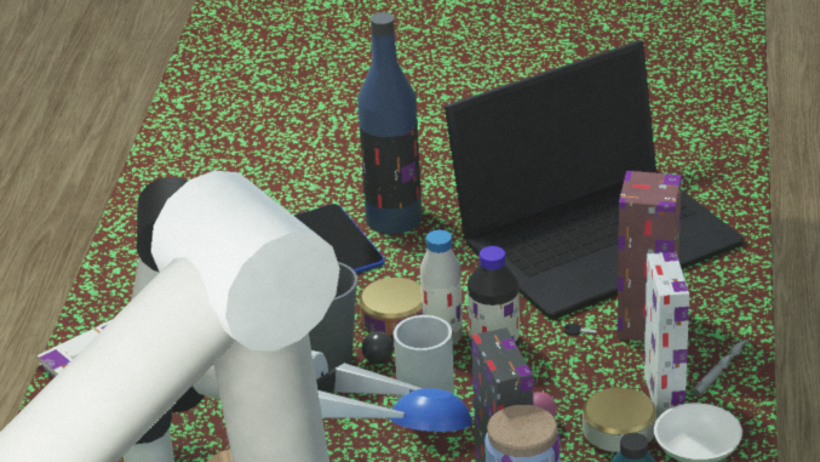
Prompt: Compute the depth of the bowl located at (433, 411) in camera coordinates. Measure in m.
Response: It's roughly 2.3m from the lens.

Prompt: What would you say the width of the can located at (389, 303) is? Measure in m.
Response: Around 0.07m across.

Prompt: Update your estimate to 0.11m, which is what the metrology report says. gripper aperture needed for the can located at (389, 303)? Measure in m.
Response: 0.11m wide.

